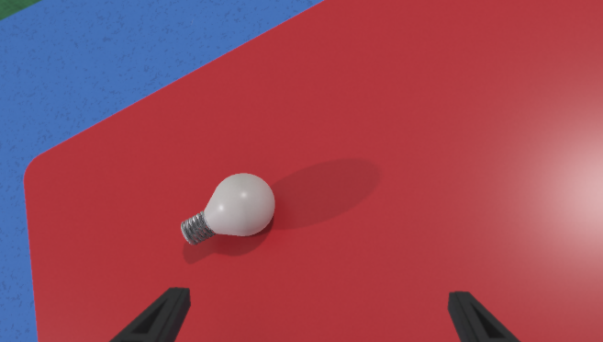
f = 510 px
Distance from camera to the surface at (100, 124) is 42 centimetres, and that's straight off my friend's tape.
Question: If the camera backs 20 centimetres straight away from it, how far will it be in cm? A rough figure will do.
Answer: 62

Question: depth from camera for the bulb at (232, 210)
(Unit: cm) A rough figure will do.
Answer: 30

